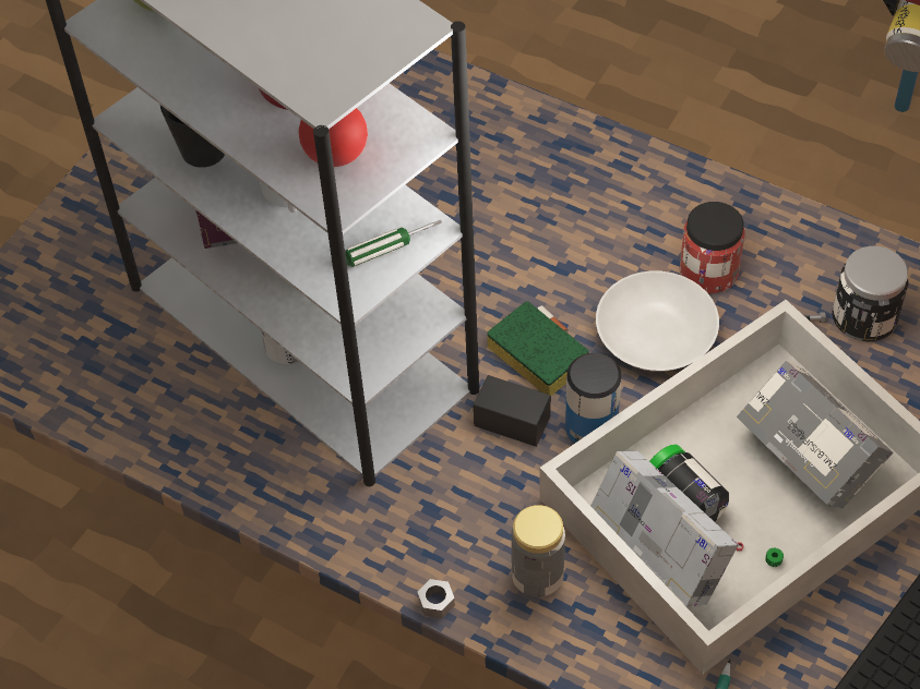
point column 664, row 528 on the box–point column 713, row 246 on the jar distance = 1.4 feet
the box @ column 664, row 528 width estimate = 0.3 feet
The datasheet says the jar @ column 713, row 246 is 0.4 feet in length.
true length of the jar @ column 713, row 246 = 0.4 feet
